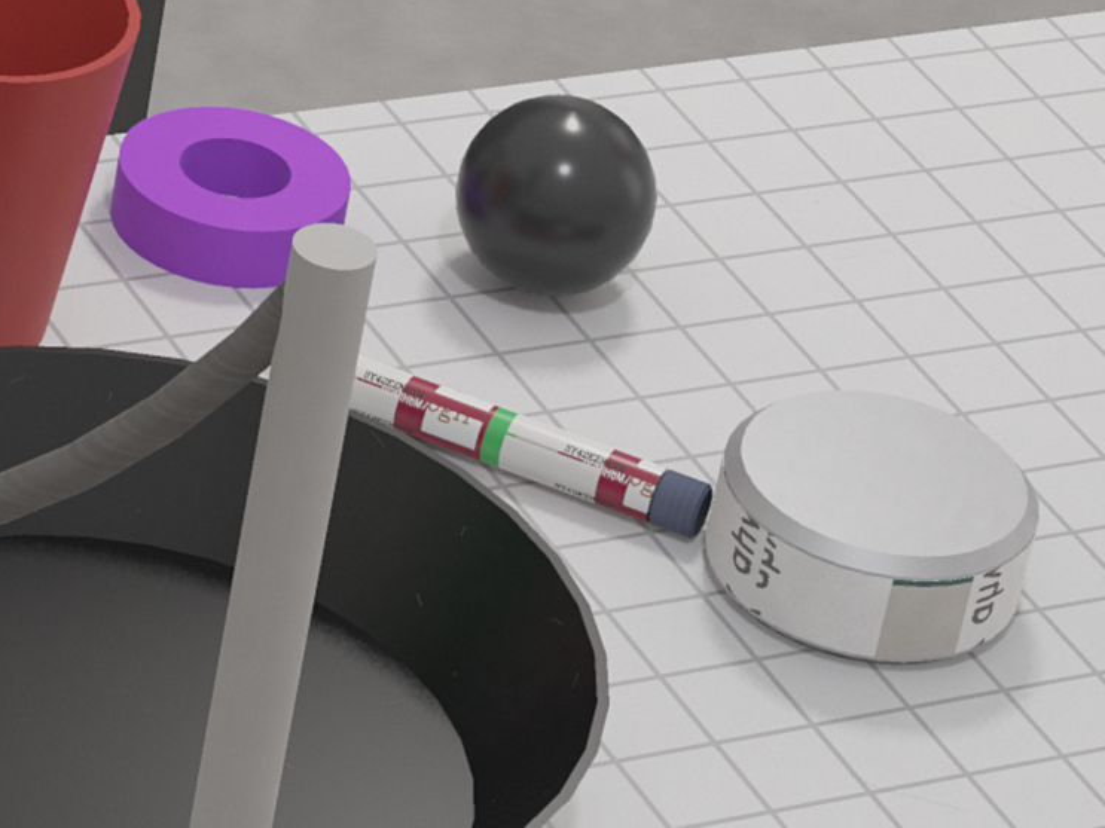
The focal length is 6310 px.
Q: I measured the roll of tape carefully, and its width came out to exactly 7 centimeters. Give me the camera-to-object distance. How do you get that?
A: Physical size = 7.0 cm (from the question)
Edges: (114, 178), (346, 216)
Size in the image = √((346 - 114)² + (216 - 178)²) = 235 px
Distance from the camera = focal length × physical size / size in the image = 6310 × 7.0 / 235 = 188.0 cm
